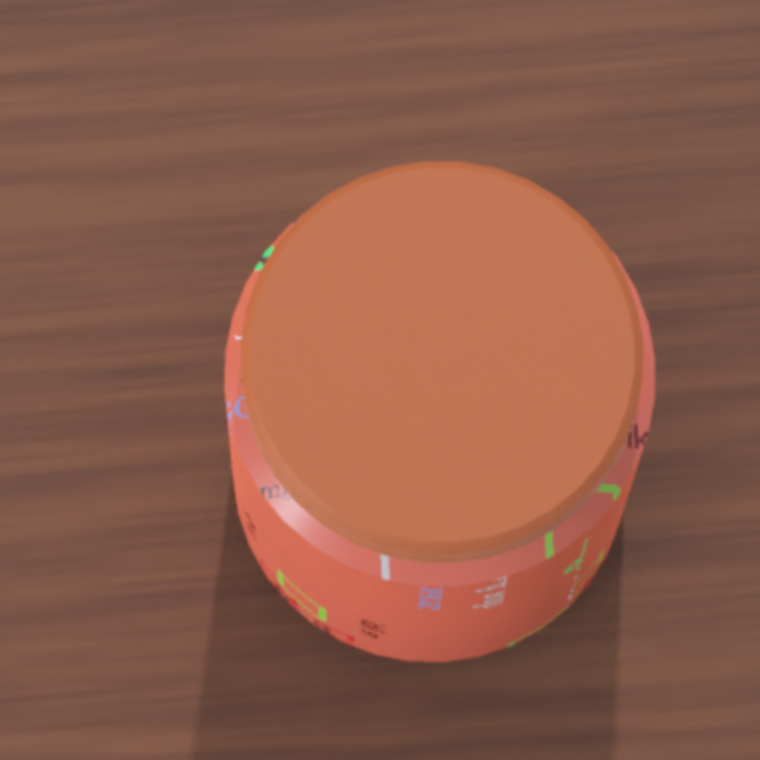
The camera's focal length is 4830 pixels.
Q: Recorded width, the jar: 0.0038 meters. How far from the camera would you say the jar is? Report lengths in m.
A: Close to 0.98 meters.
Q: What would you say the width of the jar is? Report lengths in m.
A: That 0.0038 meters doesn't fit this picture. I'd estimate 0.088 meters.
